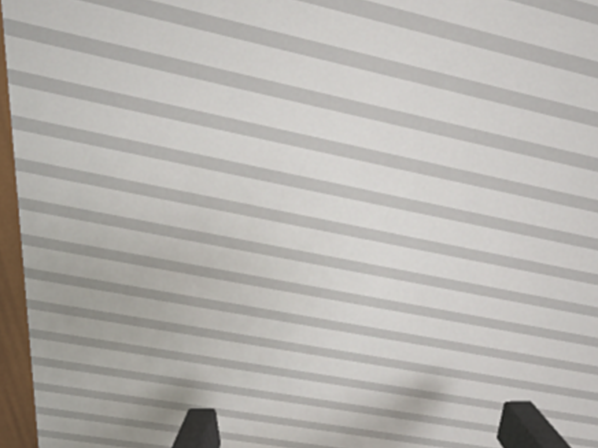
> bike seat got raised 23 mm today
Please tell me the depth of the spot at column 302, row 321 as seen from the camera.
approx. 86 mm
